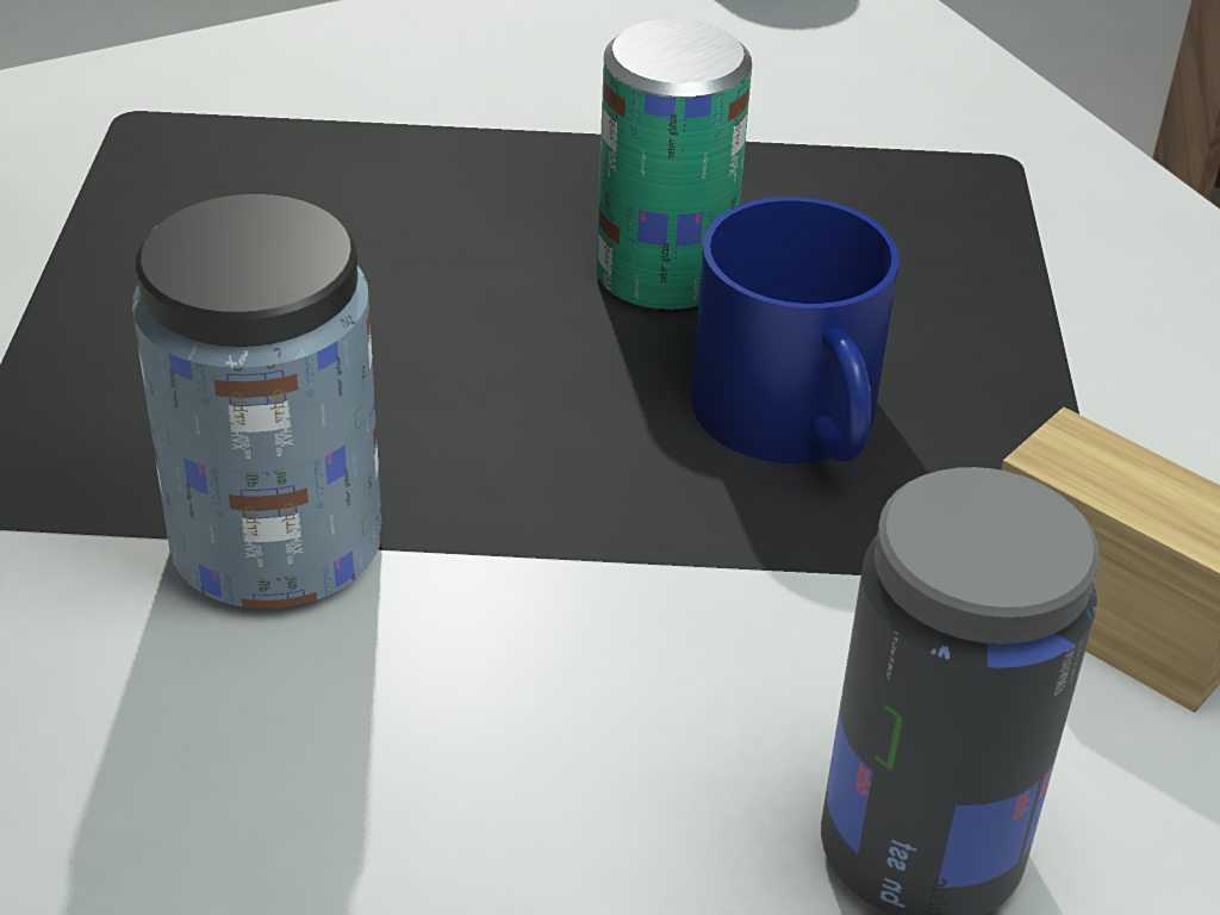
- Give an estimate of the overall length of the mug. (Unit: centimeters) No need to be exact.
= 12
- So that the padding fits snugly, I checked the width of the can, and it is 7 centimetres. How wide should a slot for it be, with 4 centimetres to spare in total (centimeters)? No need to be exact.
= 11
